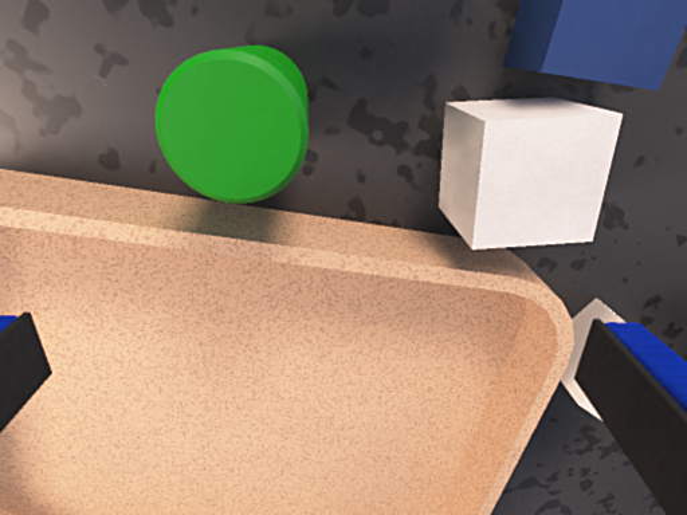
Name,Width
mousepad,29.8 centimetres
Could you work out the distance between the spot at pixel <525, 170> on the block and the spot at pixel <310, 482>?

16.5 centimetres

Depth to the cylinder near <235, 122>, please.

7.8 centimetres

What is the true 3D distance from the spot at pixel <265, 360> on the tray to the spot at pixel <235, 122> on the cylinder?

10.9 centimetres

